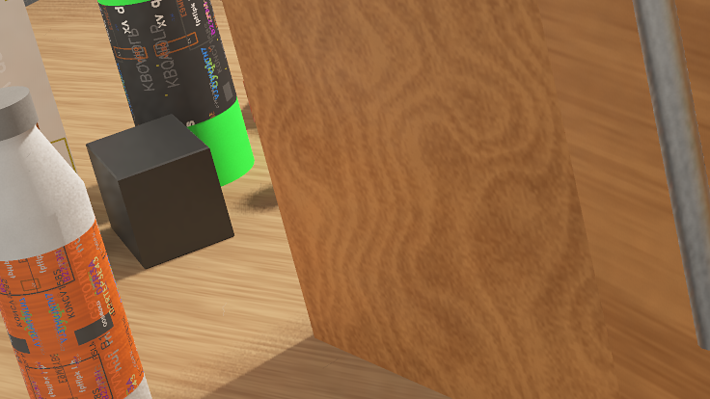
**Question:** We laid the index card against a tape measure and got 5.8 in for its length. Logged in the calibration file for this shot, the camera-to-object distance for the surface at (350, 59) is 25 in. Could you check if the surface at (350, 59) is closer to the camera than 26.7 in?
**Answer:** Yes

